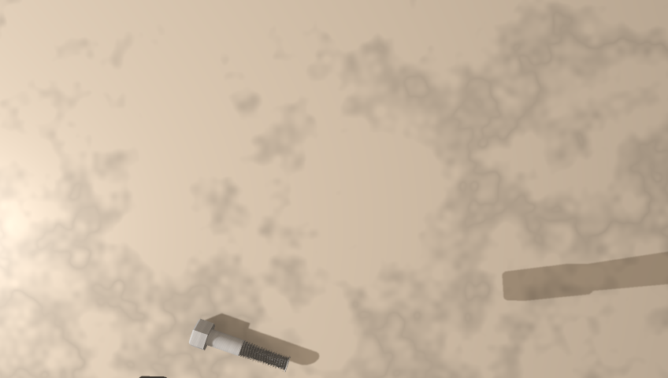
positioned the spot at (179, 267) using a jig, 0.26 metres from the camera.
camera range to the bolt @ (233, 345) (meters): 0.25
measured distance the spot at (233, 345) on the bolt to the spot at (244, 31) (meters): 0.176
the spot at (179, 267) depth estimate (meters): 0.26
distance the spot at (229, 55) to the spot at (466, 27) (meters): 0.134
